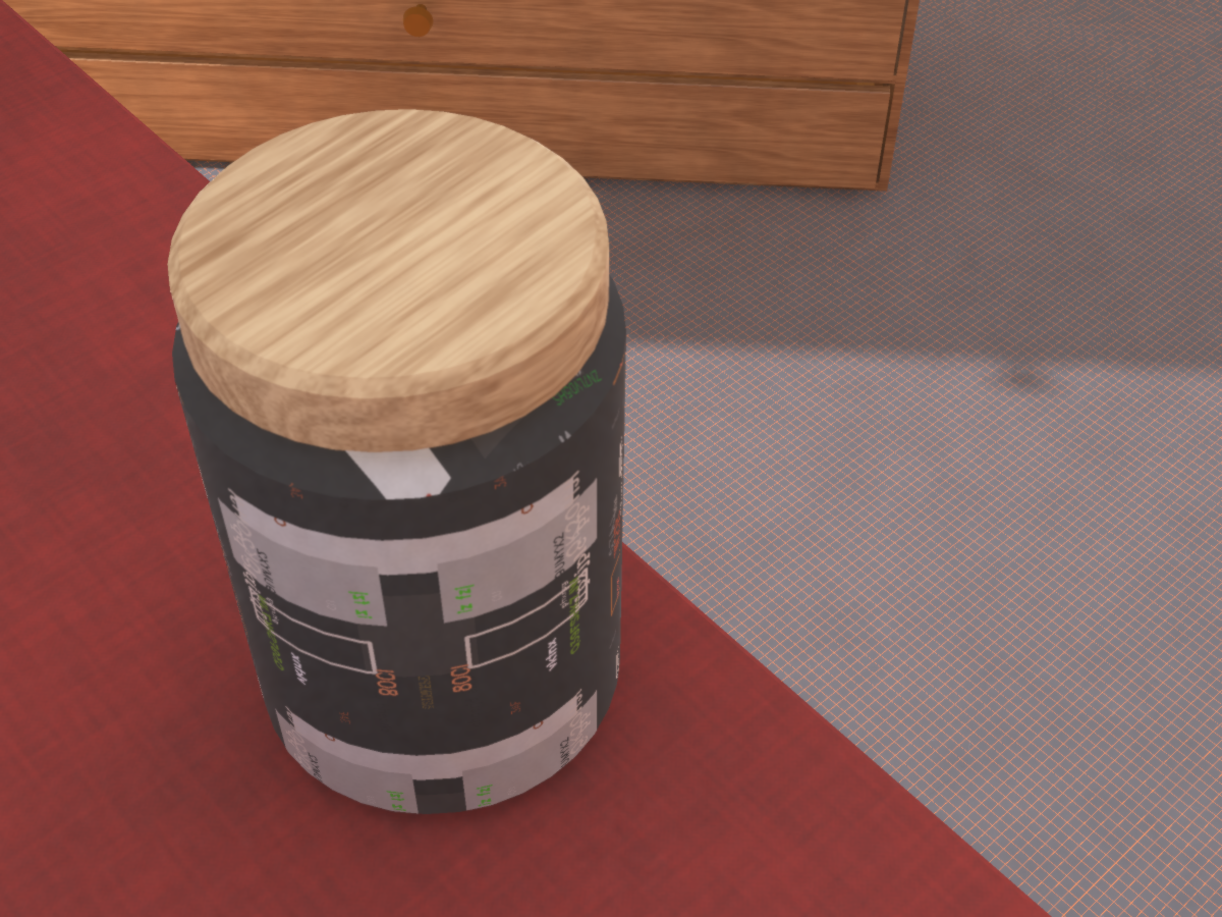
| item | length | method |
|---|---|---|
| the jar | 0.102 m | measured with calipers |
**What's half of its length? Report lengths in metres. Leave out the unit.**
0.051

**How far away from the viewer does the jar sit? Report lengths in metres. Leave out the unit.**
0.18

